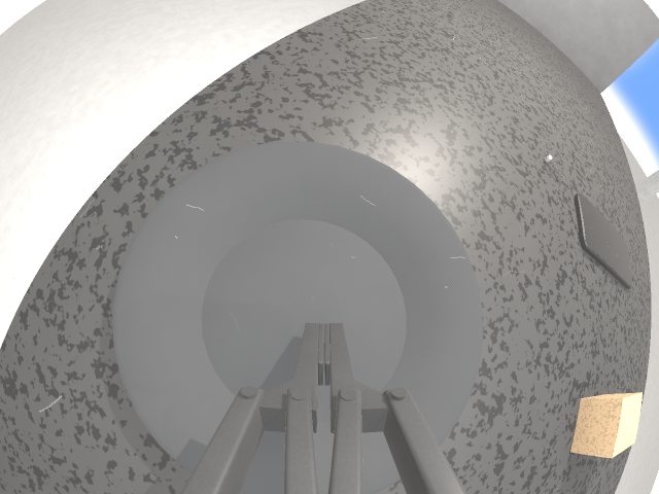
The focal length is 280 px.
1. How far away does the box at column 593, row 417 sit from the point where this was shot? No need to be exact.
13 cm.
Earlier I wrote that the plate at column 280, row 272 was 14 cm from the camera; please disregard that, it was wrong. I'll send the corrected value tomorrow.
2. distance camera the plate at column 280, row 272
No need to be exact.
13 cm.
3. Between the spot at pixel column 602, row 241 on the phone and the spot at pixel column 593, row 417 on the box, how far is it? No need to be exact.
19 cm.
